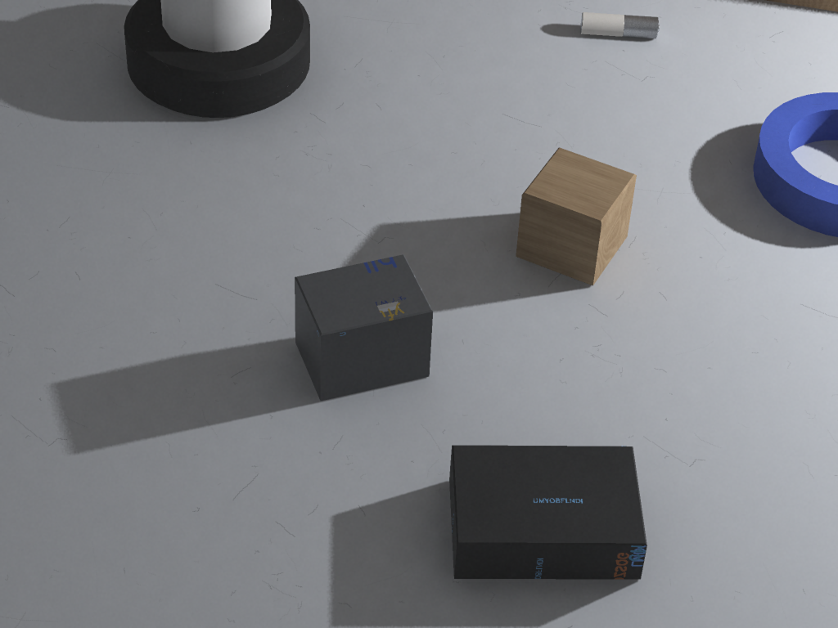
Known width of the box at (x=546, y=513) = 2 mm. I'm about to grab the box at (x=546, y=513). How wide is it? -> That 2 mm doesn't fit this picture. I'd estimate 92 mm.
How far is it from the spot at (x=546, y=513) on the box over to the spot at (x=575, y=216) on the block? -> 201 mm
